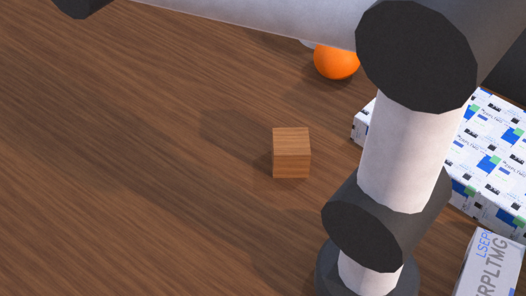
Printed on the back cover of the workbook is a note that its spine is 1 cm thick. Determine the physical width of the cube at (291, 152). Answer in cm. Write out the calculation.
Distance ≈ 70.2 cm
Endpoints: (271, 152), (310, 152)
Apparent size = 310 - 271 = 39 px
Focal length ≈ 610 px
Physical size = distance × apparent size / focal length = 70.2 × 39 / 610 = 4.5 cm
